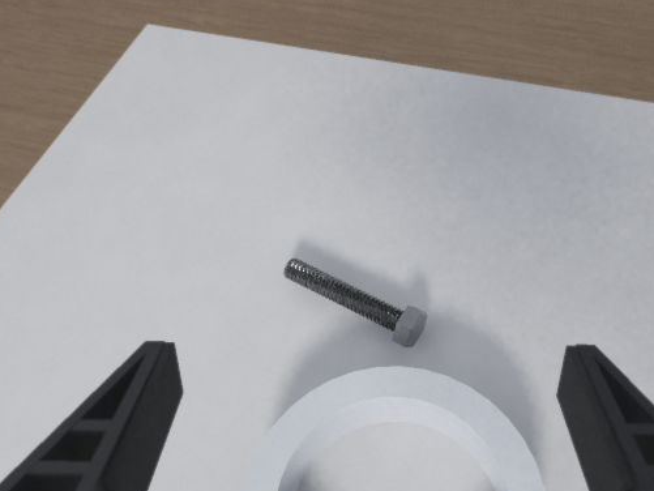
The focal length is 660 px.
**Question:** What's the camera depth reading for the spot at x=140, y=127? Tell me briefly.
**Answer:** The depth is 0.37 m.

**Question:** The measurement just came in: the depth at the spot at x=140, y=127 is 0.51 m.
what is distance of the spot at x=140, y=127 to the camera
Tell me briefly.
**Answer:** It's 0.51 m.

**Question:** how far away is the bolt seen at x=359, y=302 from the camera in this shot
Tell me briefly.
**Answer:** 0.38 m from the camera.

